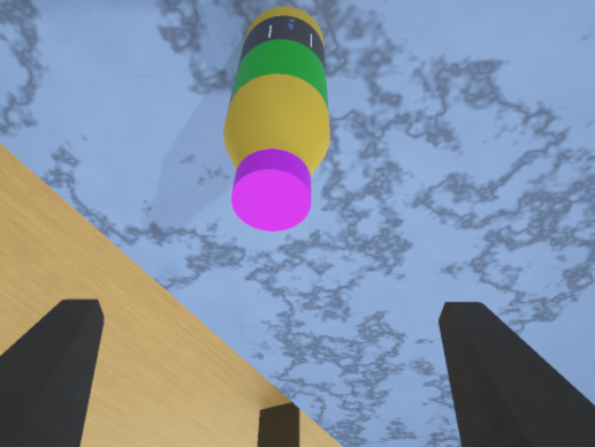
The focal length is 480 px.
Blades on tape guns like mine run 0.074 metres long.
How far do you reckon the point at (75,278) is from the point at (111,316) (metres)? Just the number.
0.25

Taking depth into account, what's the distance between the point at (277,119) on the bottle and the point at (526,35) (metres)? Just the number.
0.18

